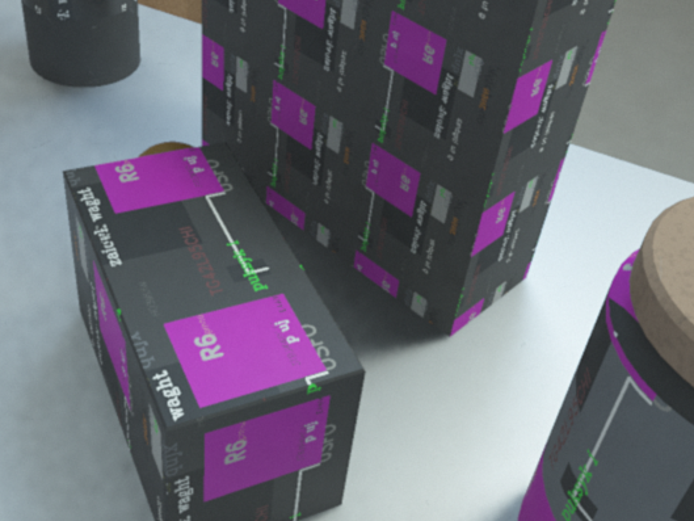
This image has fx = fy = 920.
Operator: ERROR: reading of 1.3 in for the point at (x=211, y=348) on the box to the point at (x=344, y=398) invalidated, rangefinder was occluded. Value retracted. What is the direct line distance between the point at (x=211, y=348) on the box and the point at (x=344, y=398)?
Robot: 1.7 in
